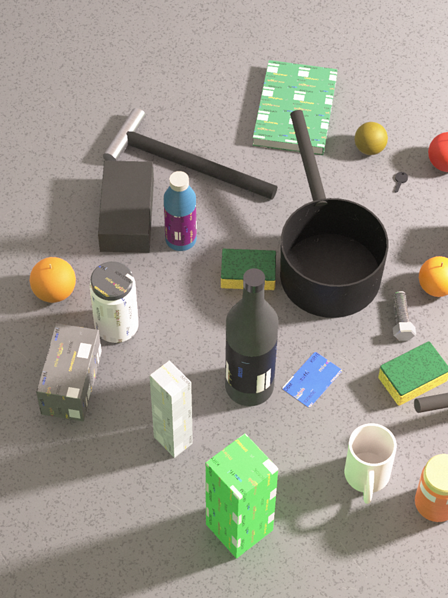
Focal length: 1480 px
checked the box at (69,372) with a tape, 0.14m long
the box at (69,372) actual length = 0.14m.
